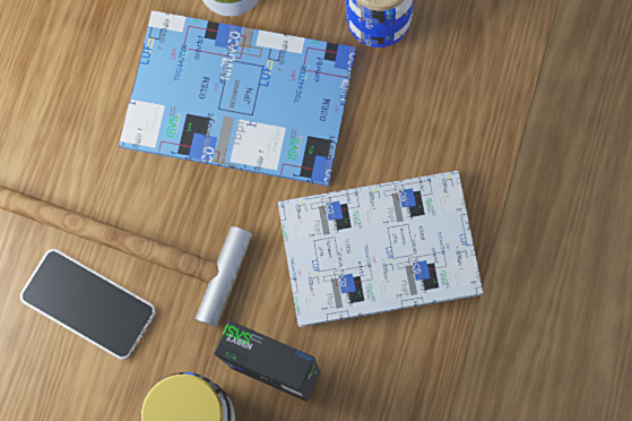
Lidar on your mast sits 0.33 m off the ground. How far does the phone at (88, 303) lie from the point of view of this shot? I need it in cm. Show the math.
True span ≈ 14.3 cm
Endpoints: (34, 272), (142, 335)
Span in pixels = √((142 − 34)² + (335 − 272)²) = 125 px
Focal length ≈ 1240 px
Depth = focal length × true span / span in pixels = 1240 × 14.3 / 125 = 141.9 cm
